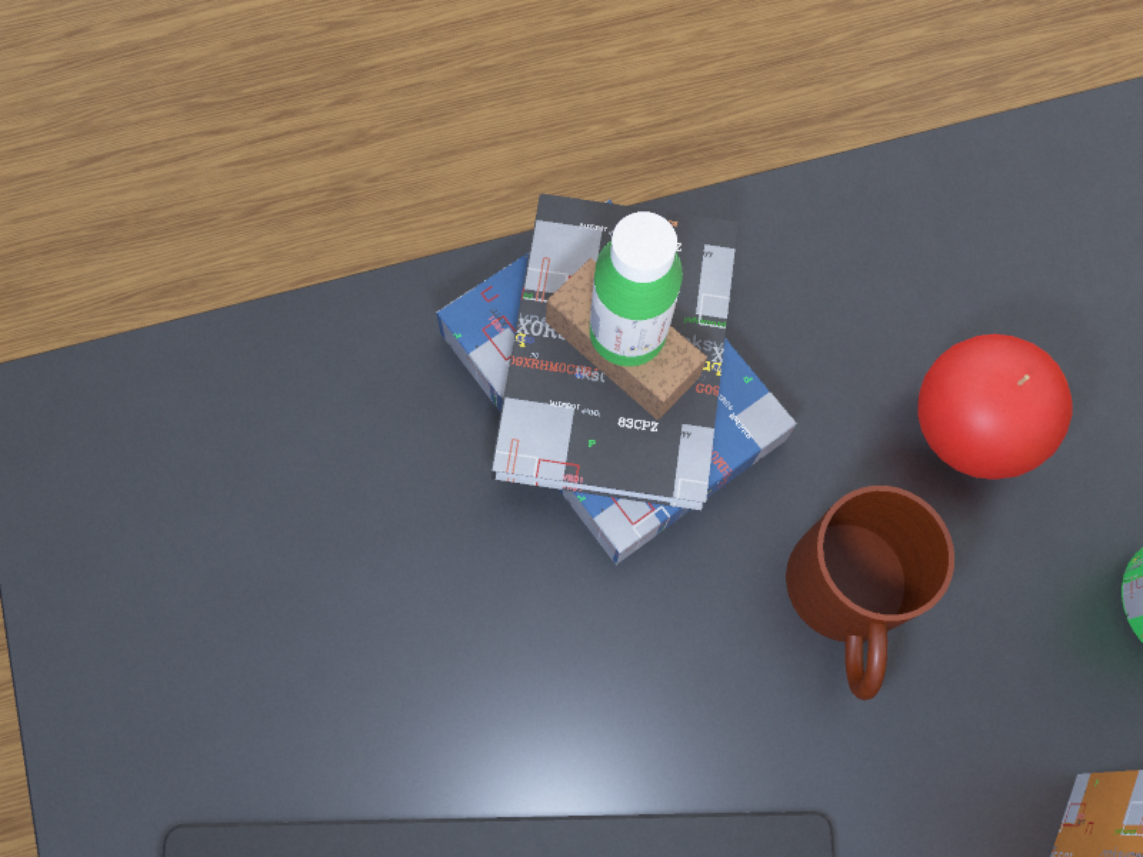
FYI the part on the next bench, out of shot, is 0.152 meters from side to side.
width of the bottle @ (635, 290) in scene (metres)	0.04
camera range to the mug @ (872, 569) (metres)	0.678
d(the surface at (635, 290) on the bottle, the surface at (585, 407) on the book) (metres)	0.12
